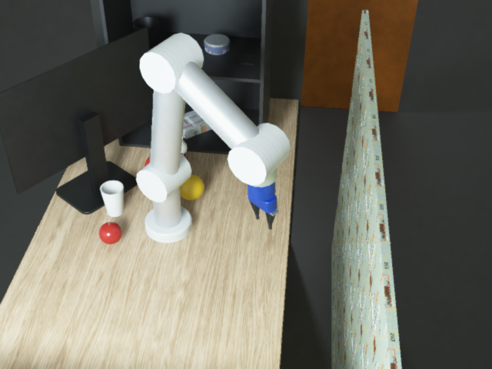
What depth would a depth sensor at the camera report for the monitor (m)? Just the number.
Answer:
1.93
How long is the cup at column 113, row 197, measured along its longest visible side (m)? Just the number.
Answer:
0.1
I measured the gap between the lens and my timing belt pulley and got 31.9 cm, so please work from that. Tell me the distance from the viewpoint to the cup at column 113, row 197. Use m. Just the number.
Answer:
1.97
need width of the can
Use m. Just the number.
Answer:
0.08
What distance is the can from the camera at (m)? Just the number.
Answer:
2.17
